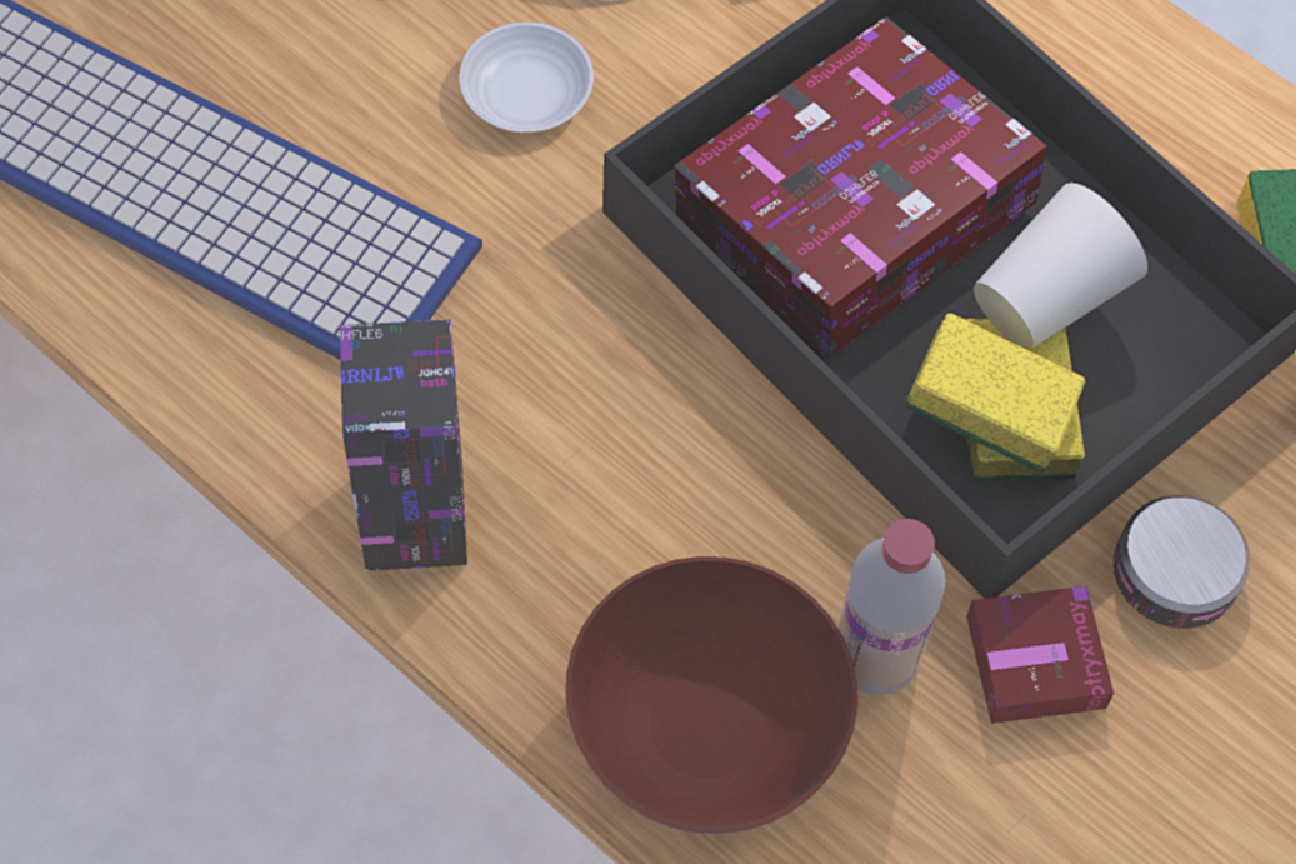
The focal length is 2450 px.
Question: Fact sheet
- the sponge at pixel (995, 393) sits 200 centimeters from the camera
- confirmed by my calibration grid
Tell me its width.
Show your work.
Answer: Depth = 200.0 cm (given)
Edges: (973, 439), (1018, 347)
Apparent size = √((1018 - 973)² + (439 - 347)²) = 102 px
Physical size = depth · apparent size / focal length = 200.0 · 102 / 2450 = 8.3 cm
